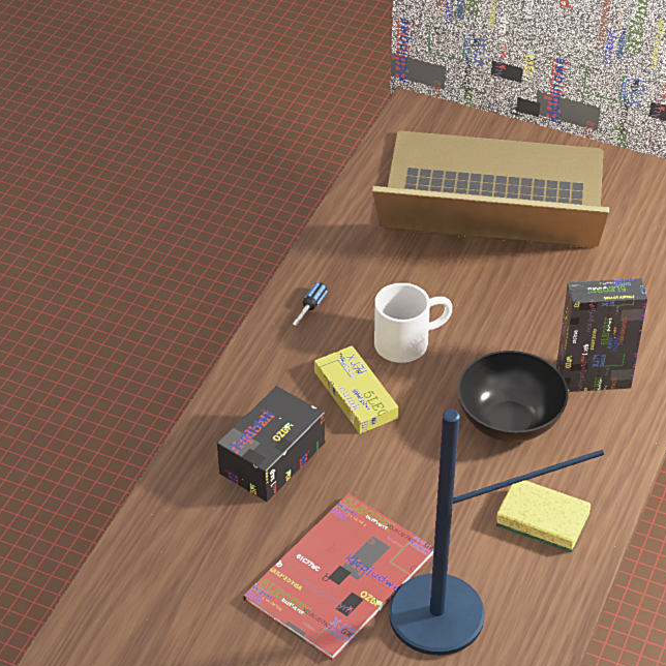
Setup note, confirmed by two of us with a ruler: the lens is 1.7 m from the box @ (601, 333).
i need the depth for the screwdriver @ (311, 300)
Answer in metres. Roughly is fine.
Approximately 1.8 m
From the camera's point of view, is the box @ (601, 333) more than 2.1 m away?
No
